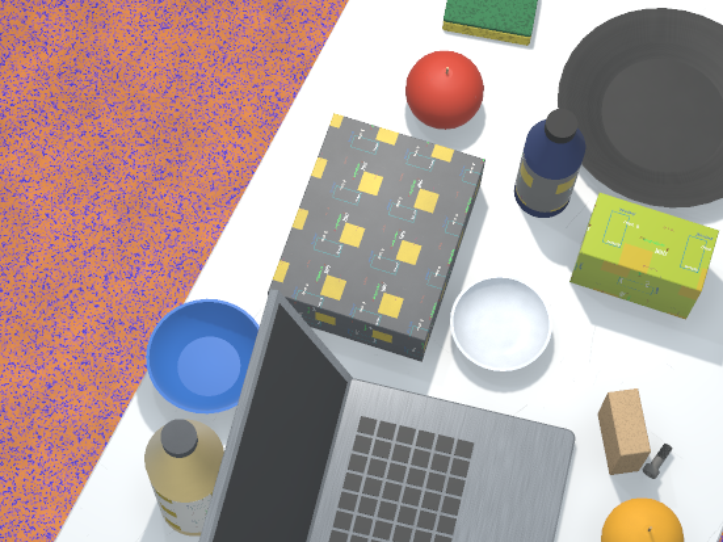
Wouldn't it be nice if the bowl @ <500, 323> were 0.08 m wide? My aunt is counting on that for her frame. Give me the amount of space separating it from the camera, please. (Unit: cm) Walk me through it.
Actual size ≈ 9.7 cm
Edge pixels: (465, 287), (536, 357)
Size in the image = sqrt((536 - 465)^2 + (357 - 287)^2) = 100 px
Focal length ≈ 1790 px
Depth = focal length * actual size / size in the image = 1790 * 9.7 / 100 = 173.6 cm
